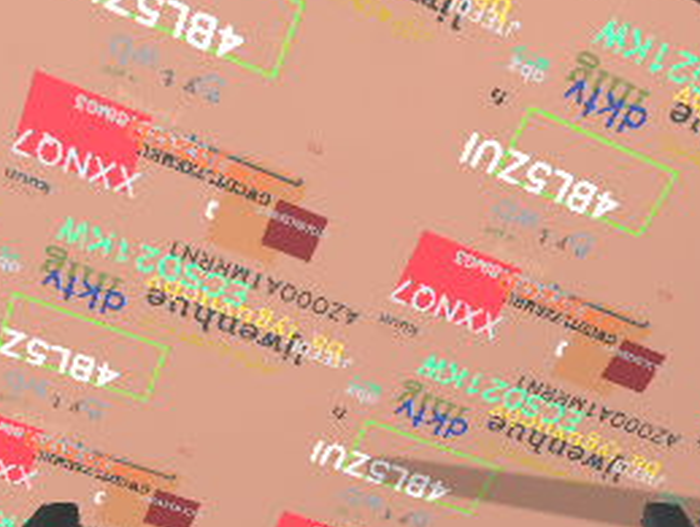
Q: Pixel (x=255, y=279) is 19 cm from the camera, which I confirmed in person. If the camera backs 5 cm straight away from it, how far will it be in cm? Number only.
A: 24
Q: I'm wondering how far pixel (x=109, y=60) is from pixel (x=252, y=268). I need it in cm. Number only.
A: 4.1
